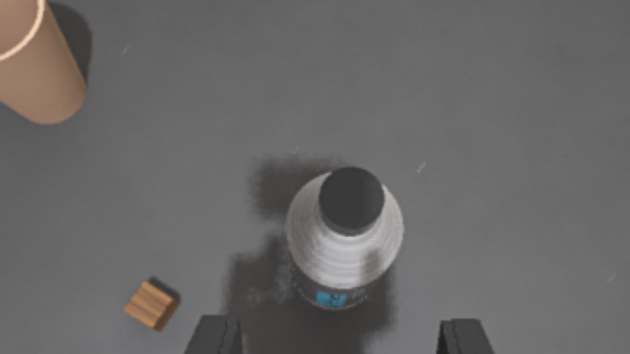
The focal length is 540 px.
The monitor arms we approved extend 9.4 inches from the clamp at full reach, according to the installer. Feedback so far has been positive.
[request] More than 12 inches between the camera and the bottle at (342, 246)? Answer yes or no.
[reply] no
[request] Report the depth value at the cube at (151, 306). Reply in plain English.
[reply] 13.8 inches, roughly.
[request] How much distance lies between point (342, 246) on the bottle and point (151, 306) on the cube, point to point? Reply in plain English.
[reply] Estimated: 6.2 inches.
